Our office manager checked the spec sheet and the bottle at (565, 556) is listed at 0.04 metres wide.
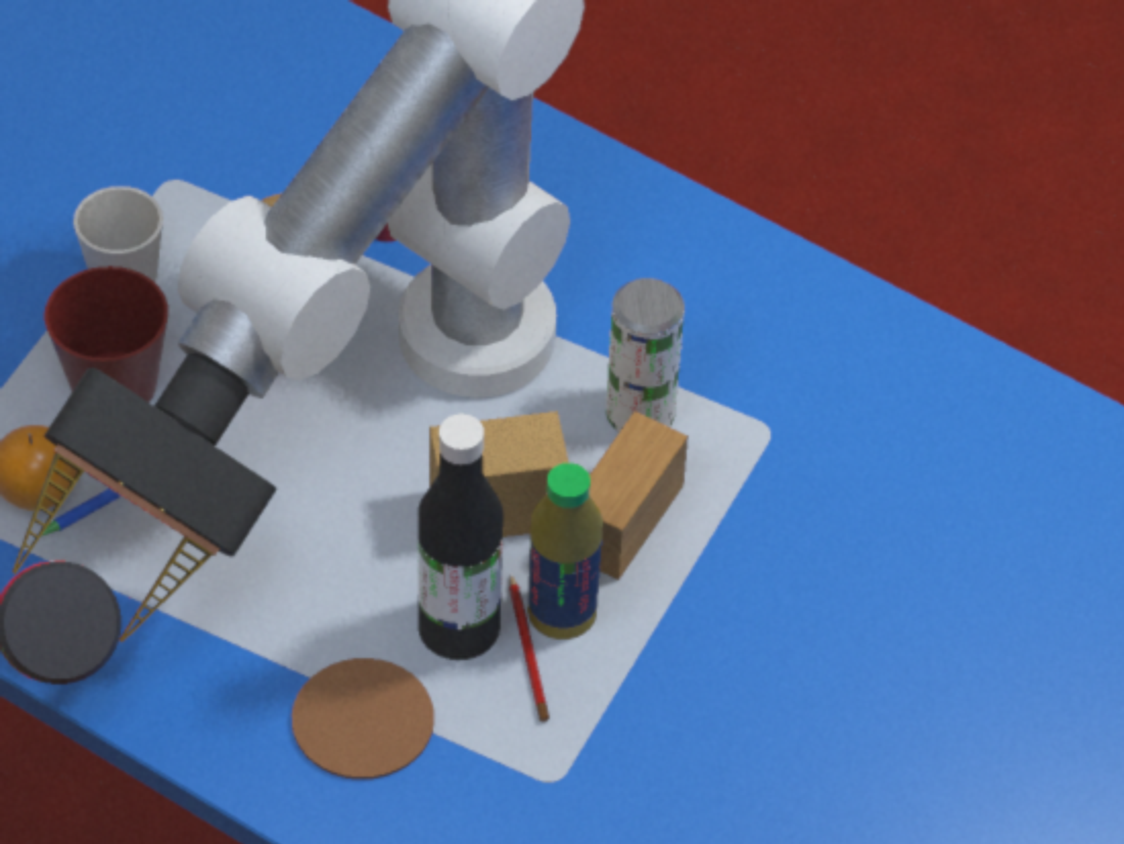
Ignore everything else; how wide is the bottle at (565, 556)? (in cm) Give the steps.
Actual size = 4.0 cm (as stated)
So the width is 4.0 cm.
